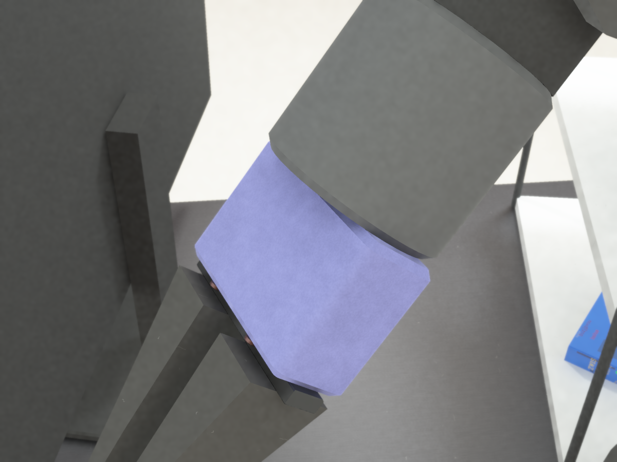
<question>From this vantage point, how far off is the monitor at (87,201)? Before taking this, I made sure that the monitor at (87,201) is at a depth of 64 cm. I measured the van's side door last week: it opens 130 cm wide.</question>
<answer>The depth of the monitor at (87,201) is 64 cm.</answer>
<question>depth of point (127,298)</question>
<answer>The camera is separated from point (127,298) by 90.4 cm.</answer>
